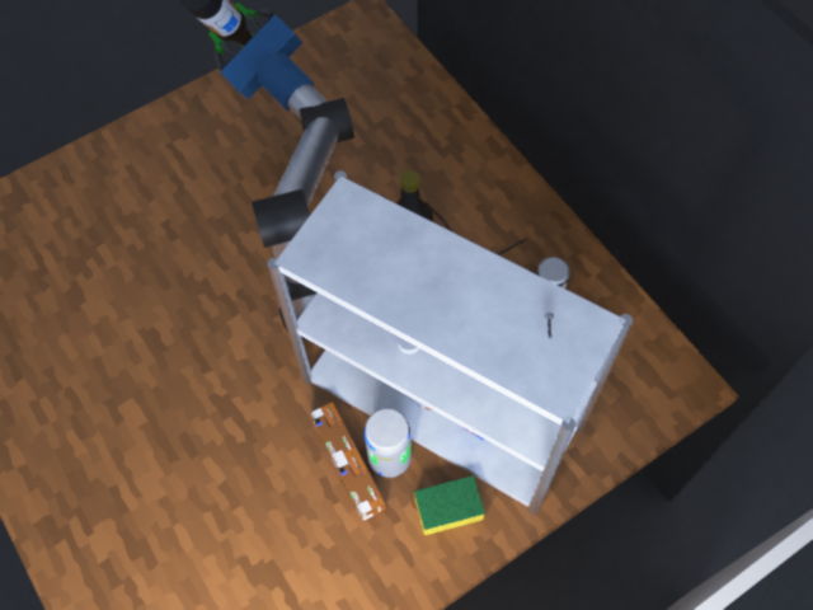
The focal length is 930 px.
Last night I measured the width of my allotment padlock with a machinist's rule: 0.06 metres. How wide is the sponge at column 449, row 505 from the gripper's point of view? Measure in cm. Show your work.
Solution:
Depth ≈ 147.8 cm
Endpoints: (419, 513), (479, 496)
Size in the image = √((479 - 419)² + (513 - 496)²) = 62 px
Physical size = depth × size in the image / focal length = 147.8 × 62 / 930 = 9.9 cm
